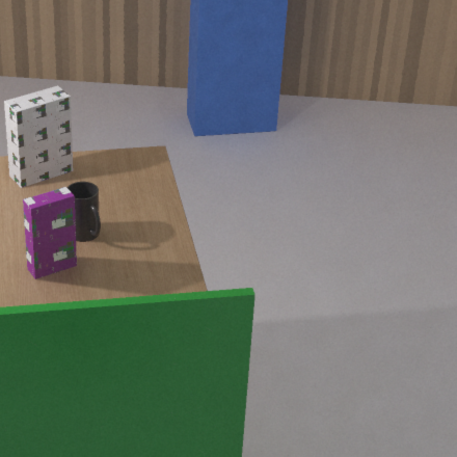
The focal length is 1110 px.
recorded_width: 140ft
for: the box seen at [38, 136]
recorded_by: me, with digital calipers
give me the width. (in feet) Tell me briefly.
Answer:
That 140ft doesn't fit this picture. I'd estimate 0.5ft.
